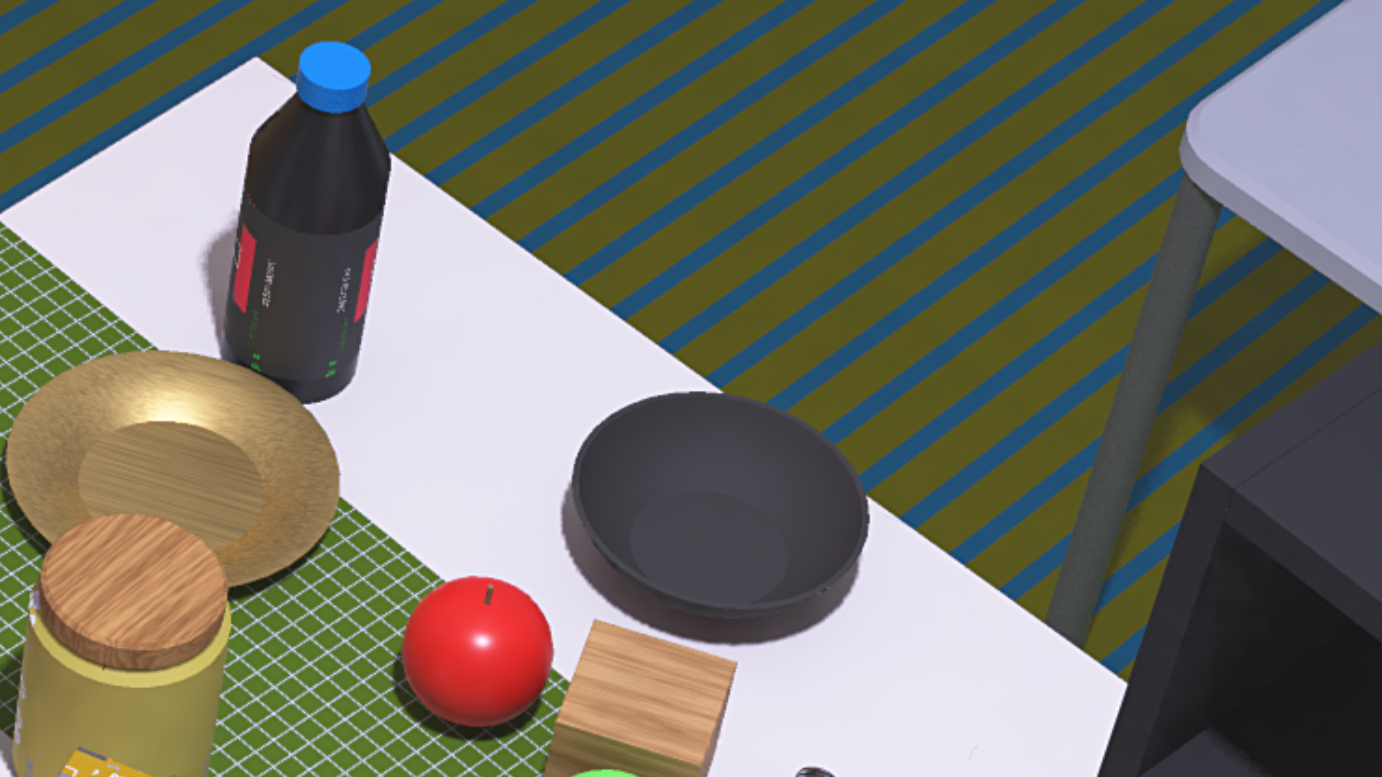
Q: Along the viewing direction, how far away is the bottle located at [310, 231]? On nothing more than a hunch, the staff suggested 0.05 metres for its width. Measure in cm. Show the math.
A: Physical size ≈ 5.9 cm
Edge pixels: (241, 210), (379, 232)
Apparent size = sqrt((379 - 241)^2 + (232 - 210)^2) = 140 px
Focal length ≈ 5650 px
Depth = focal length * physical size / apparent size = 5650 * 5.9 / 140 = 238.1 cm
